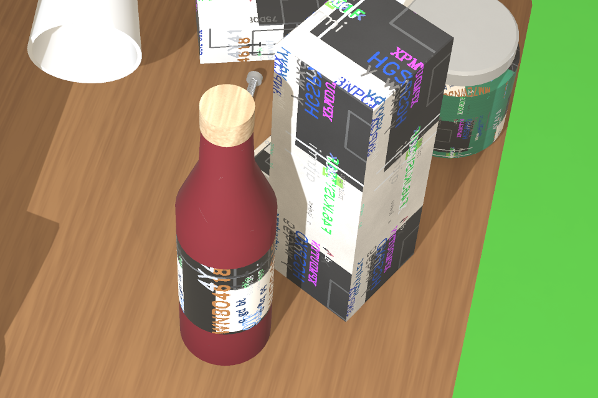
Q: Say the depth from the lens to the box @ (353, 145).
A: About 88.1 centimetres.
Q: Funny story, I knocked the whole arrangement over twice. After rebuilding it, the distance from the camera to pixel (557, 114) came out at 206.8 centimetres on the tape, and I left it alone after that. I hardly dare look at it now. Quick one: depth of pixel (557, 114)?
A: It's 206.8 centimetres away.
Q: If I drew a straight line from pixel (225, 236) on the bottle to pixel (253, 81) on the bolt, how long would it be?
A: 26.9 centimetres
